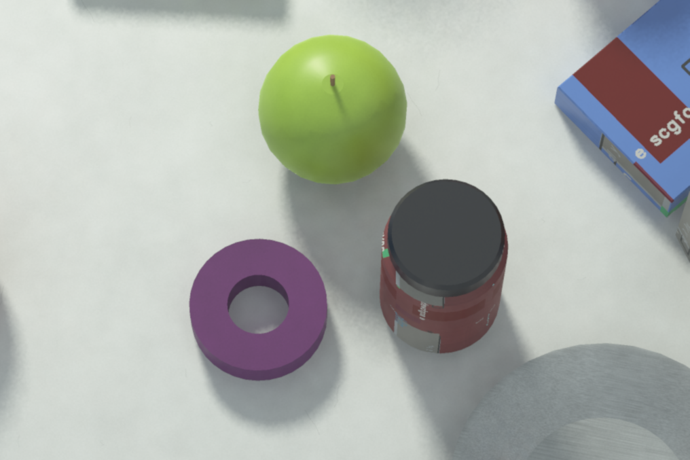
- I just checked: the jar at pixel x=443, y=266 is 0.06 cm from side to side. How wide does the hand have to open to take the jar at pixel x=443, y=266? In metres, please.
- That 0.06 cm doesn't fit this picture. I'd estimate 0.06 meters.
